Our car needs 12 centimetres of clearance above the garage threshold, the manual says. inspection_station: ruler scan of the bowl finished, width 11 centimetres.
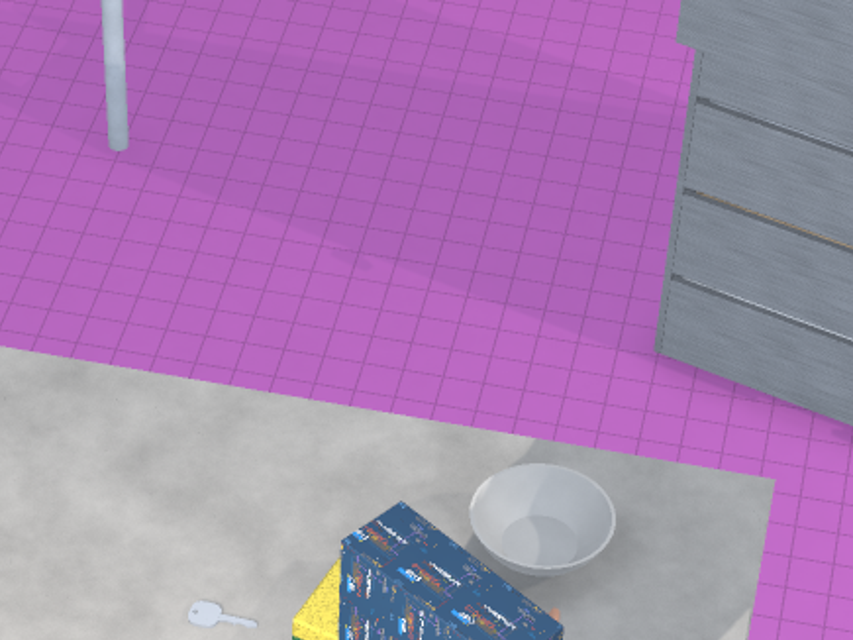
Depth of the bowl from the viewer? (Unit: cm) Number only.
220
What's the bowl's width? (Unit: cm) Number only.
11
